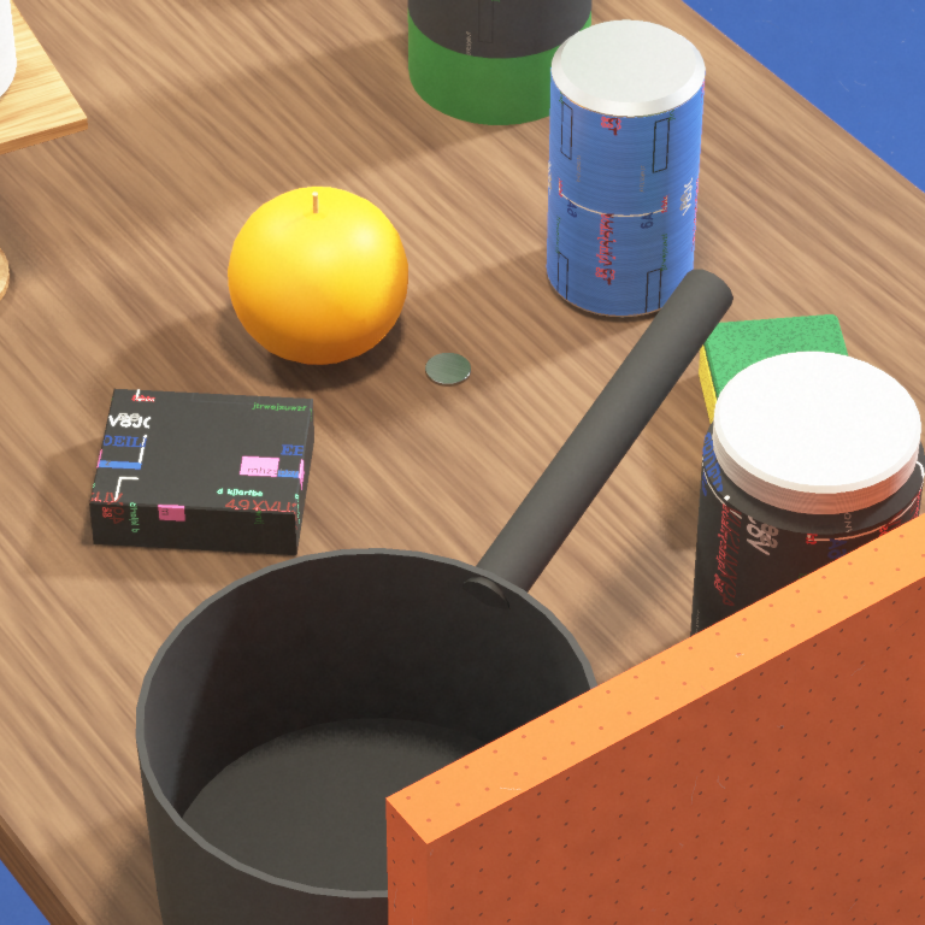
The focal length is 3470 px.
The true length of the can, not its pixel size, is 13 cm.
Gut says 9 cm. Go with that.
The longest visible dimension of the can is 13 cm.
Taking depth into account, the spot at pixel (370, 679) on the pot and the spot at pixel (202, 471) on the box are 14 cm apart.
